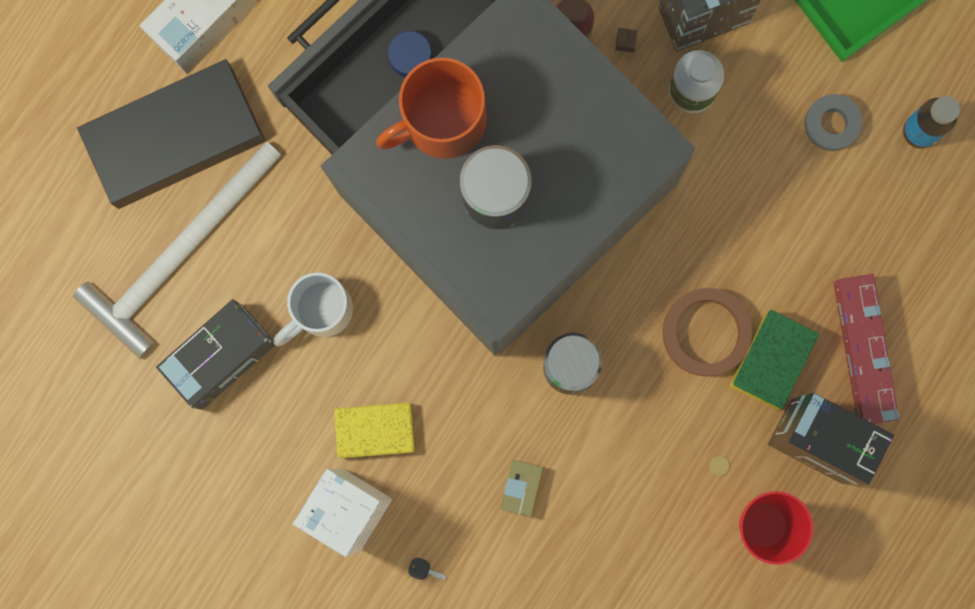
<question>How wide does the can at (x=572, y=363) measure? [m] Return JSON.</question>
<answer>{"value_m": 0.07}</answer>
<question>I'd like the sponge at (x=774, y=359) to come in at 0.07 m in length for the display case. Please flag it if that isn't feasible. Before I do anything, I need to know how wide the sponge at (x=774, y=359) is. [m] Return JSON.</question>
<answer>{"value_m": 0.07}</answer>
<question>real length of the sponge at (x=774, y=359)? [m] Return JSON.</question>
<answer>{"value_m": 0.1}</answer>
